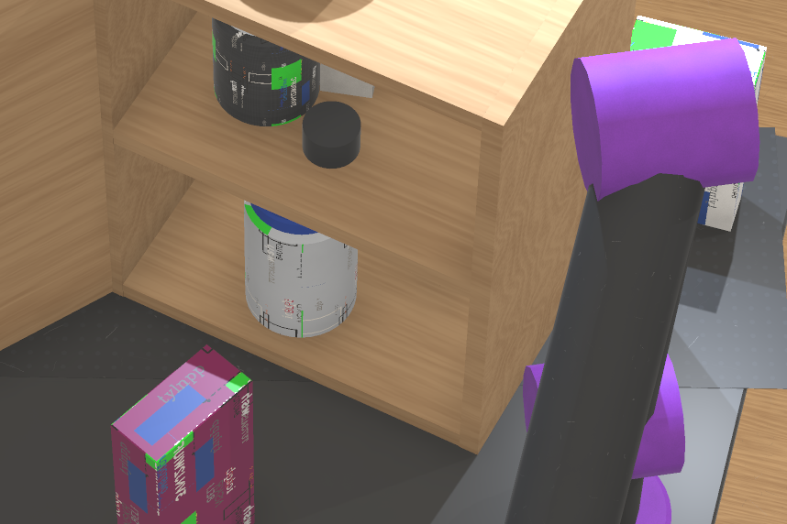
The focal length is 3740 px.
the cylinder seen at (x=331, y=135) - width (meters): 0.04
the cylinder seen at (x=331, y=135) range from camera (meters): 2.57
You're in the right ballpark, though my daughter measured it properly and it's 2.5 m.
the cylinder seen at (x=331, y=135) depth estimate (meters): 2.5
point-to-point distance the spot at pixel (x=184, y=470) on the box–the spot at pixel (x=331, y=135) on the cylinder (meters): 0.25
